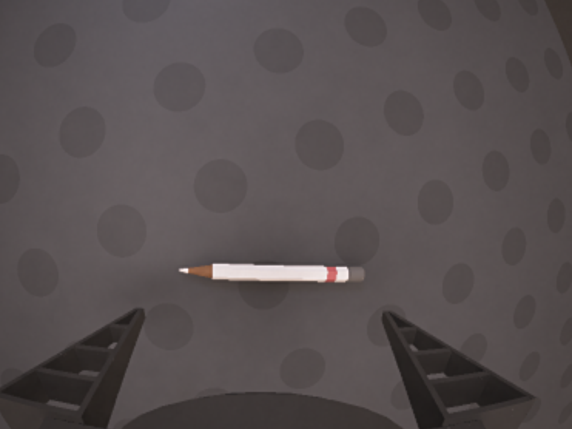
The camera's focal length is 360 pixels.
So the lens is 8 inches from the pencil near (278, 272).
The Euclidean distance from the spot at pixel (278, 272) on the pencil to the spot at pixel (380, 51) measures 6 inches.
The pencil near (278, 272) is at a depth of 8 inches.
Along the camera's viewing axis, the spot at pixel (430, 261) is 9 inches out.
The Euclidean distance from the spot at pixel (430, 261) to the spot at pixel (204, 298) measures 6 inches.
